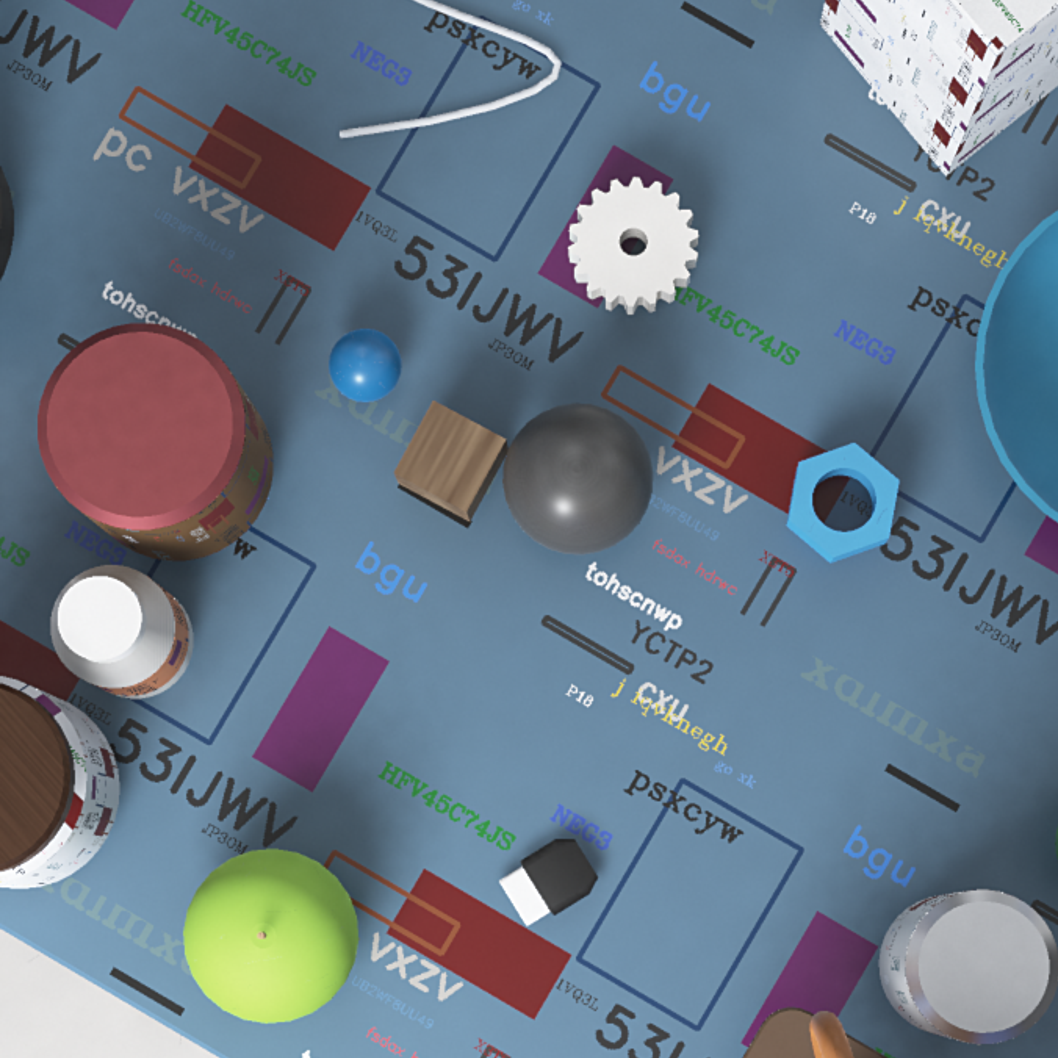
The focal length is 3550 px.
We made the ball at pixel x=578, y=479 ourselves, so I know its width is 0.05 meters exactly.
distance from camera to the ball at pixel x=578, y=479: 1.18 meters
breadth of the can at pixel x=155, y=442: 0.06 meters
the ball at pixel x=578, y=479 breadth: 0.05 meters
